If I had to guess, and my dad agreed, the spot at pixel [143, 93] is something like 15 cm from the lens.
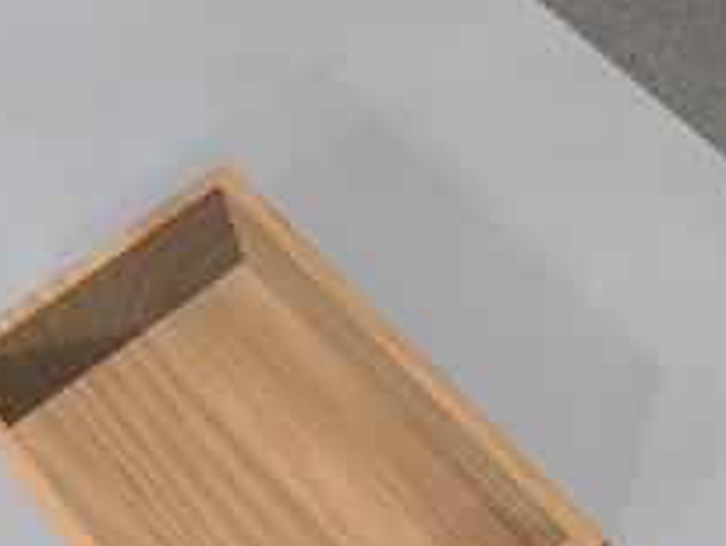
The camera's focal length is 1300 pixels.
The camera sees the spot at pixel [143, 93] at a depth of 31.5 cm.
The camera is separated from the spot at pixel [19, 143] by 31.1 cm.
